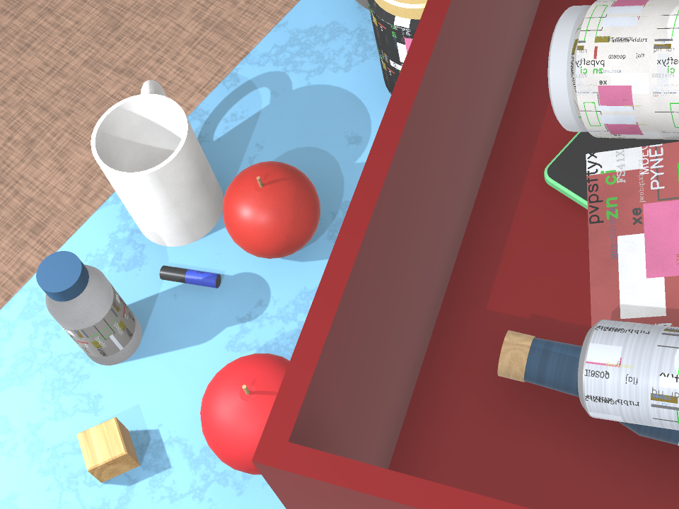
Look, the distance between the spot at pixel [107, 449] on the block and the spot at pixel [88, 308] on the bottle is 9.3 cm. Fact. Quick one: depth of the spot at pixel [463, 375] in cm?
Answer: 73.8 cm from the camera.
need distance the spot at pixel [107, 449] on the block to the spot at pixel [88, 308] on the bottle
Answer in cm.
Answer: Based on your figure, 9.3 cm.
